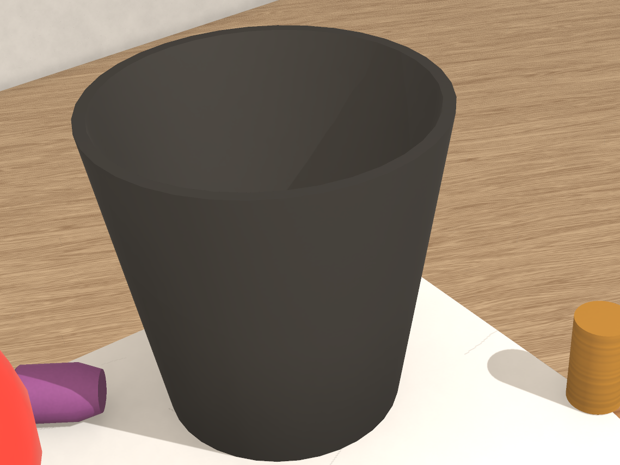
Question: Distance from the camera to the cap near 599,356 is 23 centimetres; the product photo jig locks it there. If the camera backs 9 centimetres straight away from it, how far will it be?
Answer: 32 centimetres

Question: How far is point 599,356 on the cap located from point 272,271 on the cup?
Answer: 7.6 centimetres

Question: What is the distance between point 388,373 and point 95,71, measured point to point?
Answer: 270.4 centimetres

